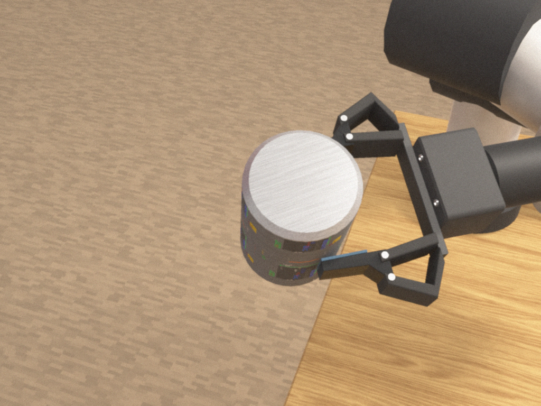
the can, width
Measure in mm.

~71 millimeters

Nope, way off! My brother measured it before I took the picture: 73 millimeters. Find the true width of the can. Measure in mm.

73 millimeters

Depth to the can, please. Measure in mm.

~380 millimeters

